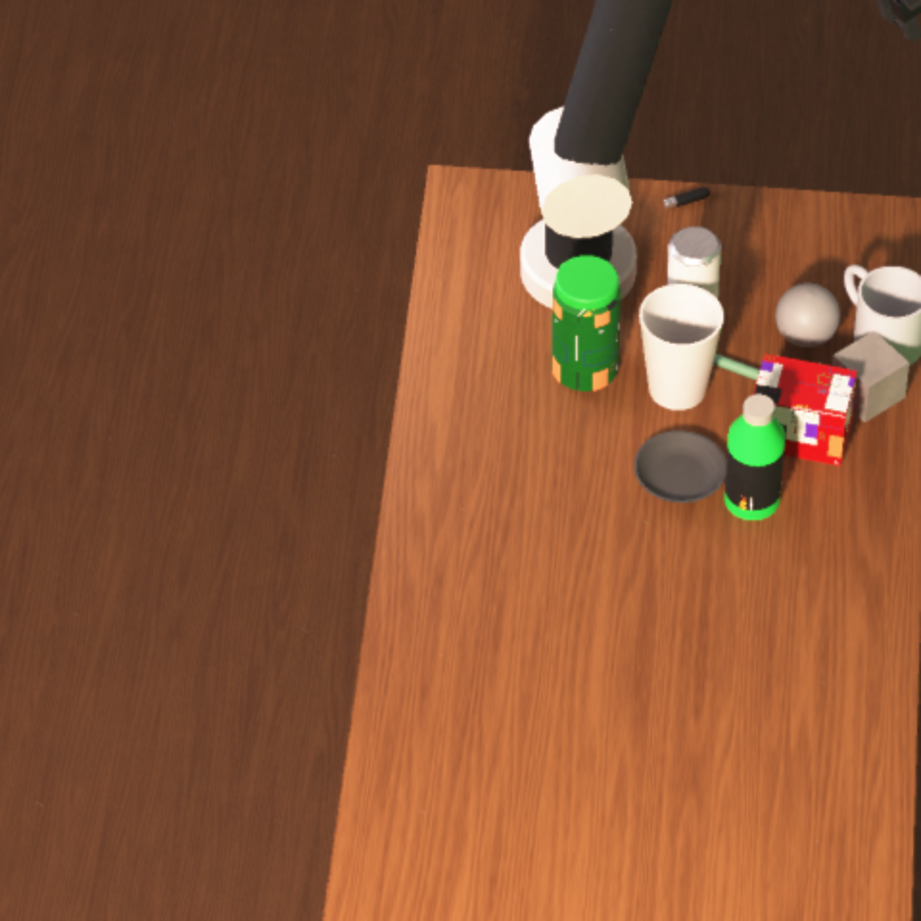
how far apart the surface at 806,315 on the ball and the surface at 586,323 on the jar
0.24 metres
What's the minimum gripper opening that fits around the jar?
0.07 metres
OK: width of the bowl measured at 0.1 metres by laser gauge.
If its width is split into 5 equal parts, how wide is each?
0.02 metres
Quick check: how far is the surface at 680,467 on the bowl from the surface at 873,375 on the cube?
0.24 metres
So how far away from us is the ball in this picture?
4.55 metres
